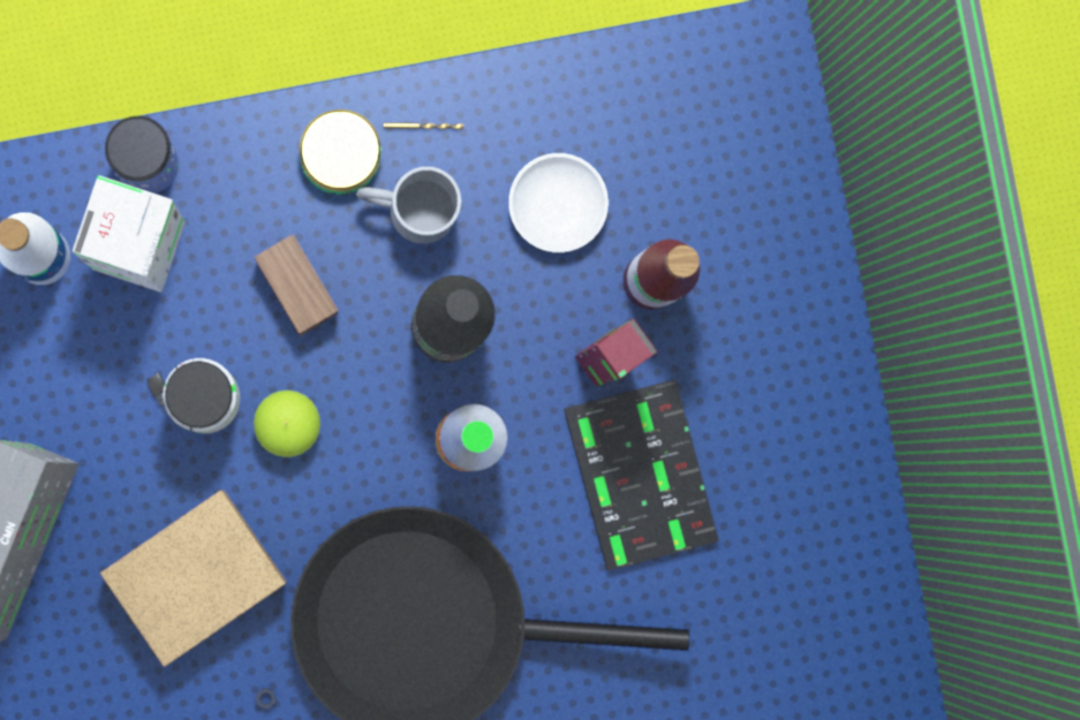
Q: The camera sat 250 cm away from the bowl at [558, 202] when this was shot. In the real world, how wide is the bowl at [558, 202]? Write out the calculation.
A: Distance = 250.0 cm (your figure)
Edge pixels: (510, 202), (606, 202)
Size in pixels = 606 - 510 = 96 px
Focal length ≈ 2380 px
Real size = distance × size in pixels / focal length = 250.0 × 96 / 2380 = 10.1 cm
